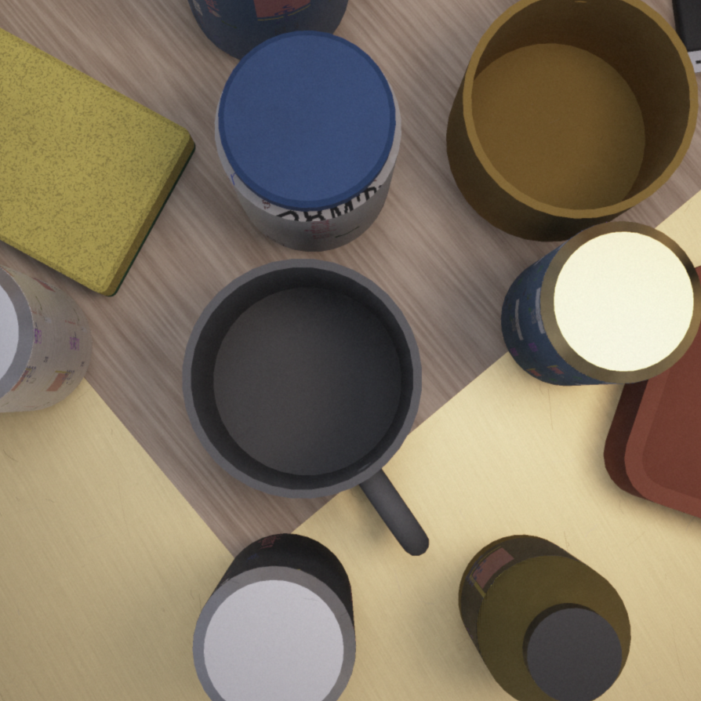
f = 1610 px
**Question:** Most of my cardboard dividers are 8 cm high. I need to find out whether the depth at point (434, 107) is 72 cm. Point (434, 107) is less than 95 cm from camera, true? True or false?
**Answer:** true

